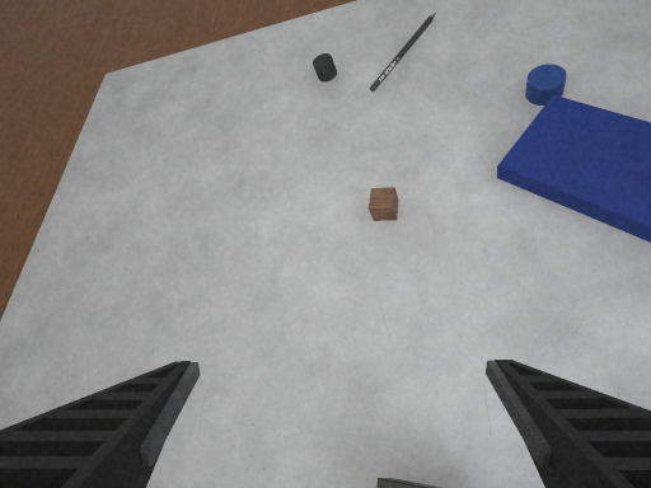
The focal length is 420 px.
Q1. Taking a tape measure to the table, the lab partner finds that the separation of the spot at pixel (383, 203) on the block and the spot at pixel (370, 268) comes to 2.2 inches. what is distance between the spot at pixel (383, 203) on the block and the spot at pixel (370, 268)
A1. 2.2 inches.

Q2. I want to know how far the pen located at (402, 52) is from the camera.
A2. 18 inches.

